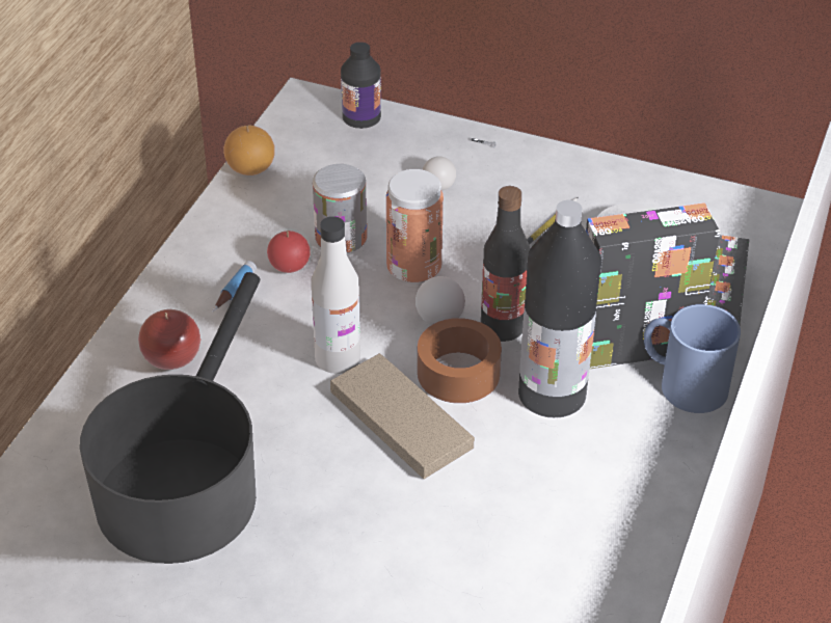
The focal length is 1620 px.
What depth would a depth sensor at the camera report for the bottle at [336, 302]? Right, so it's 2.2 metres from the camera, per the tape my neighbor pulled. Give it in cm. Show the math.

Distance = 220.0 cm, as given
There's nothing to calculate: the depth is 220.0 cm.
